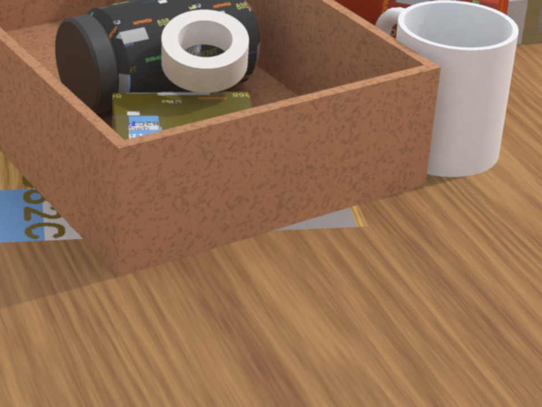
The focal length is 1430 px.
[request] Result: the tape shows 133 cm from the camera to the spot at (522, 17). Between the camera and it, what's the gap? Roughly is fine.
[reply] 133 cm
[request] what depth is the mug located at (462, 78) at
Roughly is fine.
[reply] 108 cm
